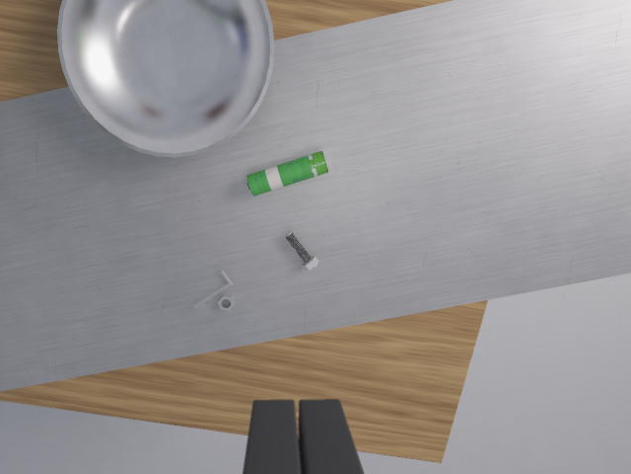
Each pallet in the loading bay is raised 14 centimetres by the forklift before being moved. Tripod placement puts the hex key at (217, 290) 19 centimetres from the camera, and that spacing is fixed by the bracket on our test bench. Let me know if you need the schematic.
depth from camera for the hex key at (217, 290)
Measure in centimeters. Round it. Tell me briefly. The camera sees the hex key at (217, 290) at a depth of 19 centimetres.
